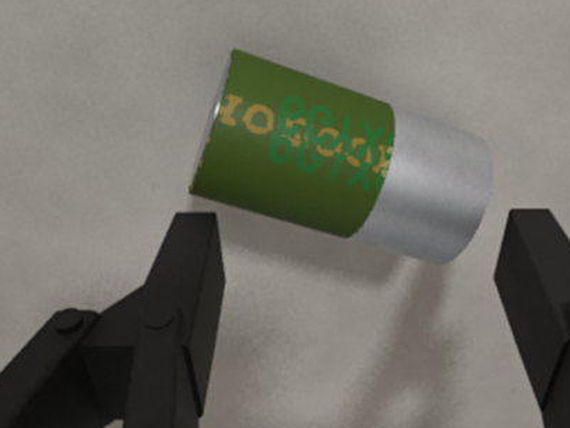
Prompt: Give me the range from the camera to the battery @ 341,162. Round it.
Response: Approx. 5 in

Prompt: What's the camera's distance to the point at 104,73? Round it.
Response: Approx. 6 in

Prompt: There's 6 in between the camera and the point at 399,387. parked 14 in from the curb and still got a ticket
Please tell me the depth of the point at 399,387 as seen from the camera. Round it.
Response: 6 in

